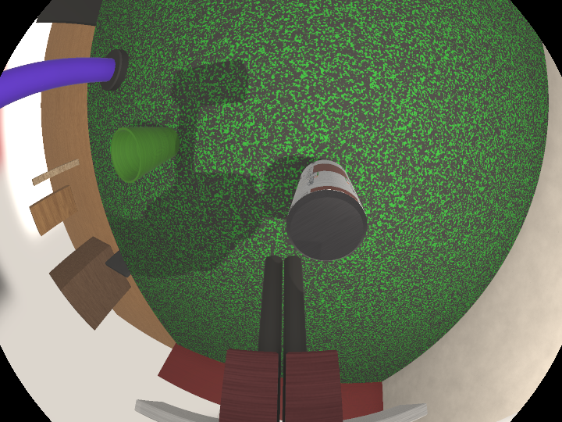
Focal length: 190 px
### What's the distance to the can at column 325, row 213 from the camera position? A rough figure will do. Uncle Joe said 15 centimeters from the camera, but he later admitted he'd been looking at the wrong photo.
14 centimeters

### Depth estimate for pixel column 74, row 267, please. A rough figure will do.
128 centimeters

